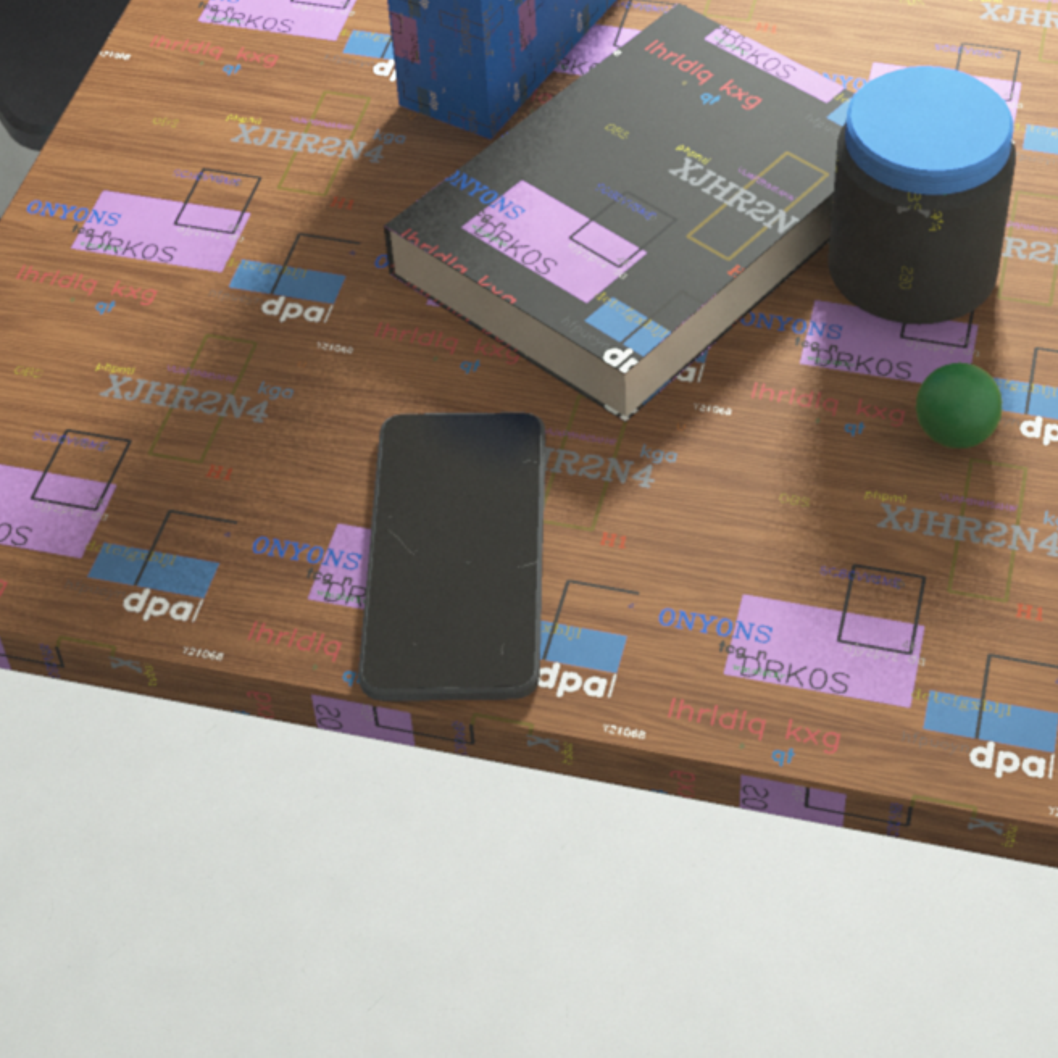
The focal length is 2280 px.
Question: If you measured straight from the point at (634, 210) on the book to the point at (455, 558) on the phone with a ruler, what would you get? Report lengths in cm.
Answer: It's about 21.4cm.

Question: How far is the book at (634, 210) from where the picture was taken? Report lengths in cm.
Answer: 112.1cm or so.

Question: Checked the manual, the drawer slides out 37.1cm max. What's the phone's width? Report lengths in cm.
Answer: Close to 7.7cm.

